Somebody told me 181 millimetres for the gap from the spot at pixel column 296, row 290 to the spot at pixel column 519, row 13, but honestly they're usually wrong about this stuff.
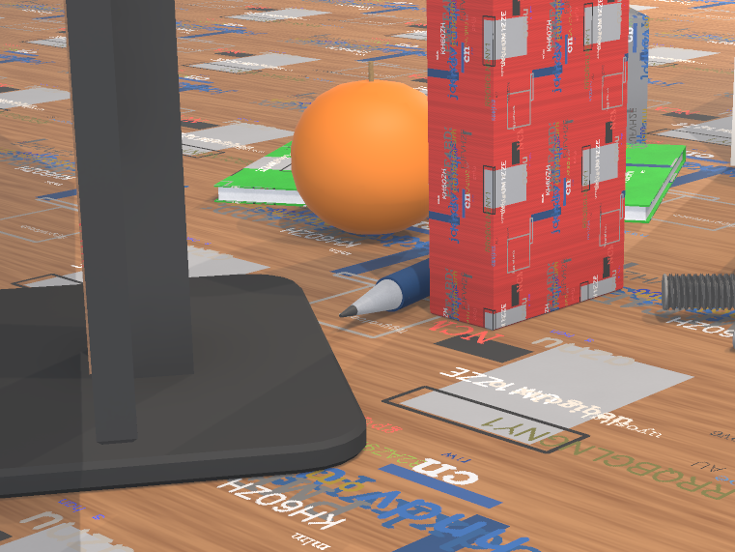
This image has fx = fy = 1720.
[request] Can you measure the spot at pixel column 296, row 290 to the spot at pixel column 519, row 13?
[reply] 153 millimetres
